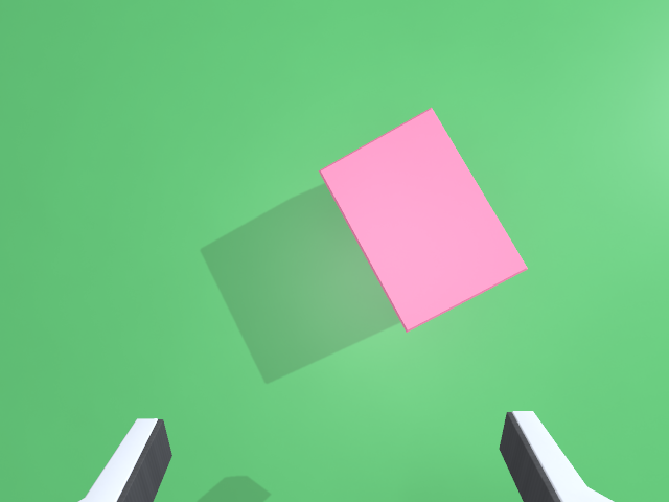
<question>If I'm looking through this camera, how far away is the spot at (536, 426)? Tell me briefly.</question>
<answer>Looks like 114 mm.</answer>
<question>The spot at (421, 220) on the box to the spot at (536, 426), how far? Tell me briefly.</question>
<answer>Straight line: 77 mm.</answer>
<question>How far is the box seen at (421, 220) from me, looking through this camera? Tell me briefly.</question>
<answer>About 152 mm from the camera.</answer>
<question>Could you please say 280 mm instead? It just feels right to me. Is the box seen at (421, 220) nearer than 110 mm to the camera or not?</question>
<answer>no</answer>
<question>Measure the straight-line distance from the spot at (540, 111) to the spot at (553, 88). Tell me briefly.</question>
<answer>Straight line: 12 mm.</answer>
